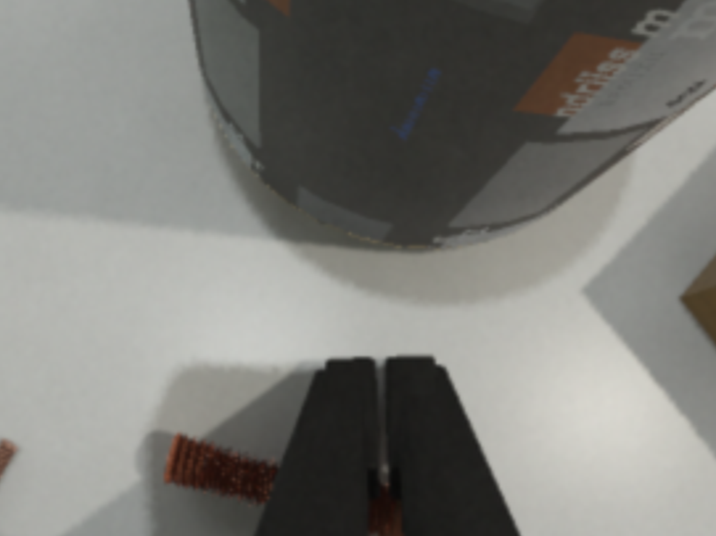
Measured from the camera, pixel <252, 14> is 6 cm away.
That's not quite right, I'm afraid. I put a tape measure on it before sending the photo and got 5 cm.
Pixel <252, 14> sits 5 cm from the camera.
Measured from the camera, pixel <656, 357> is 9 cm away.
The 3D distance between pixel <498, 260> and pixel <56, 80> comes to 7 cm.
